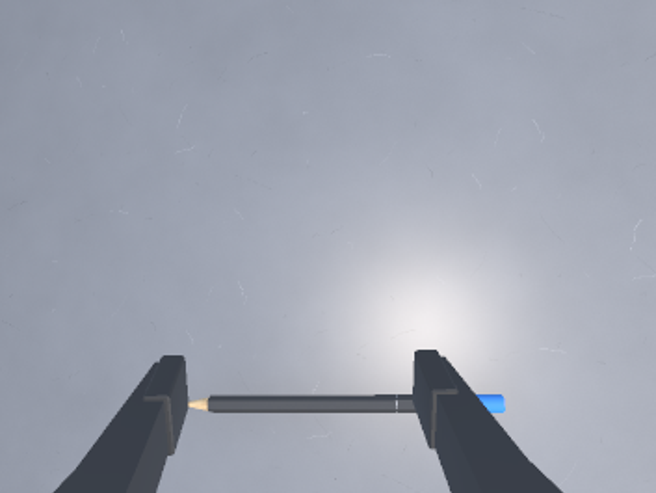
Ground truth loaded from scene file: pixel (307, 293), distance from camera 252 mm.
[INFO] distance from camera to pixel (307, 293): 252 mm
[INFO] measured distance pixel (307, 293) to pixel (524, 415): 98 mm
